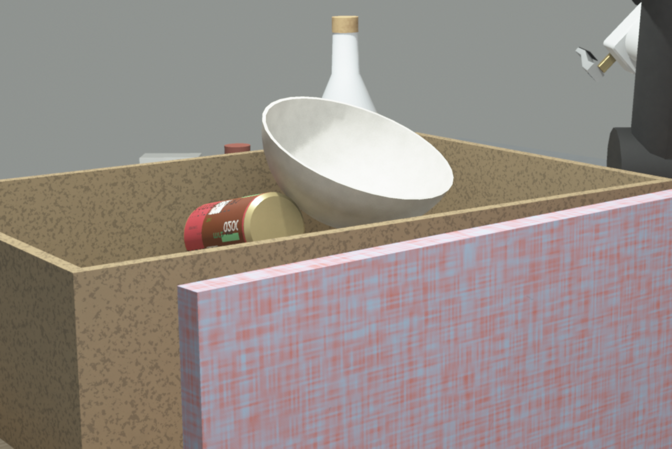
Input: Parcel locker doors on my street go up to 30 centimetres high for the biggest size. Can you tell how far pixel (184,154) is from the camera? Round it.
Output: 317 centimetres
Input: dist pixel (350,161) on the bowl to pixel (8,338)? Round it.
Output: 45 centimetres
